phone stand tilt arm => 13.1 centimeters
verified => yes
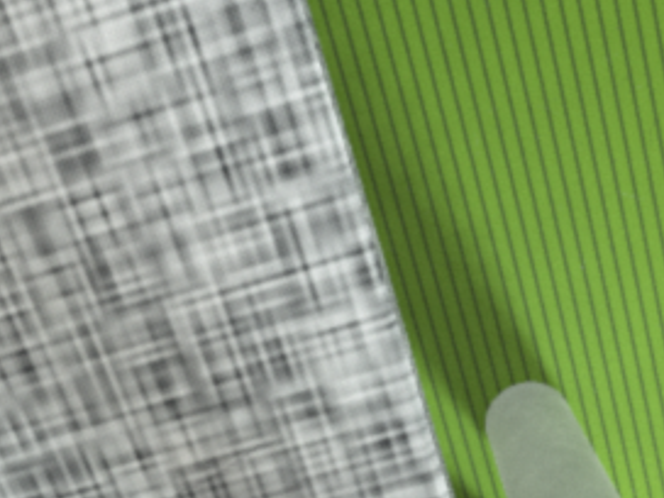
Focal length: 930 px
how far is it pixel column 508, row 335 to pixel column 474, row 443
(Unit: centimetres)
The distance is about 12.3 centimeters.
